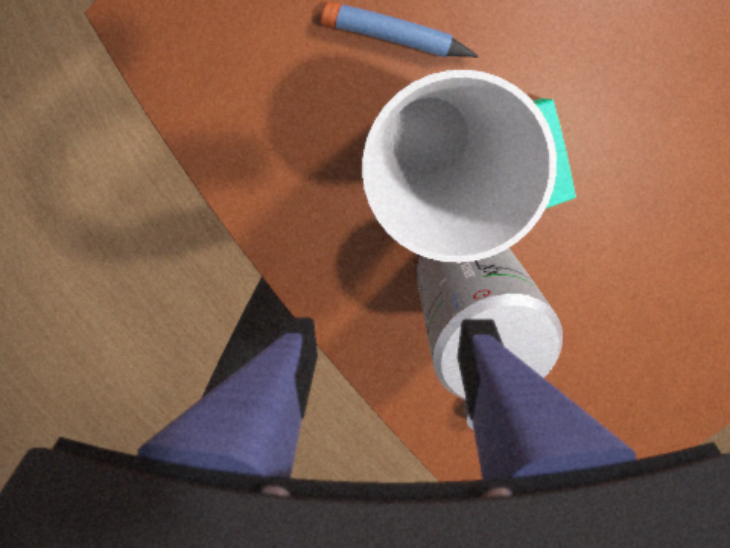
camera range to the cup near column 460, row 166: 260 millimeters
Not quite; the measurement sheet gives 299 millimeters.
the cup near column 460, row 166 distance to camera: 299 millimeters
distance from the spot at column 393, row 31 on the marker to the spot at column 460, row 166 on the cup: 113 millimeters
